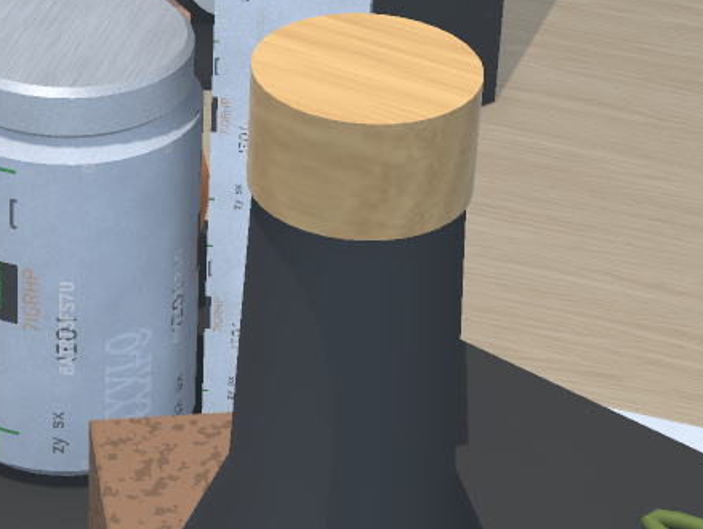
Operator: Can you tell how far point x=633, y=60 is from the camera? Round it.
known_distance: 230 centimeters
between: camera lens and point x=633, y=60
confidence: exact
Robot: 230 centimeters
